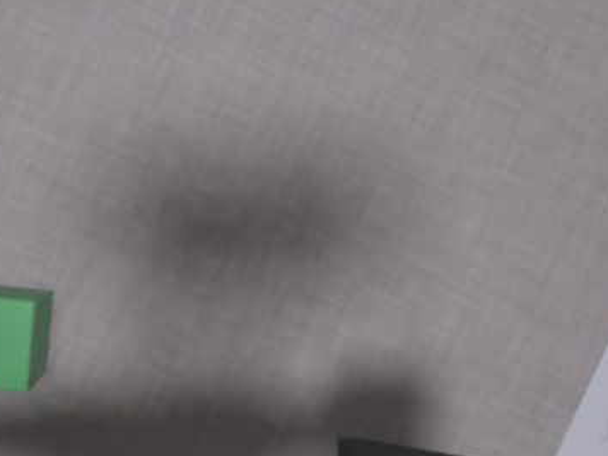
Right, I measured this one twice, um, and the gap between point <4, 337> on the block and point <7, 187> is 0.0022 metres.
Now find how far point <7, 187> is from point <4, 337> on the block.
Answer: About 0.048 metres, going by the photo. Is 0.0022 metres a typo?
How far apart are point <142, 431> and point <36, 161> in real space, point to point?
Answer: 0.092 metres
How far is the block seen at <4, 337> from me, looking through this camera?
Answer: 0.159 metres
